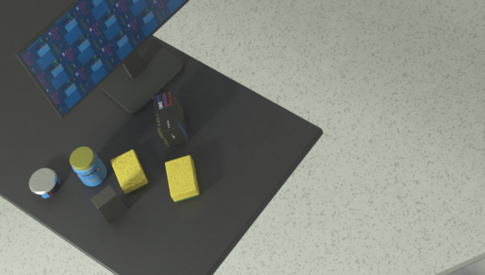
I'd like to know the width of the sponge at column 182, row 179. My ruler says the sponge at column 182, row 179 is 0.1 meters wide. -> 0.1 meters
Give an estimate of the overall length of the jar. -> ~0.15 meters
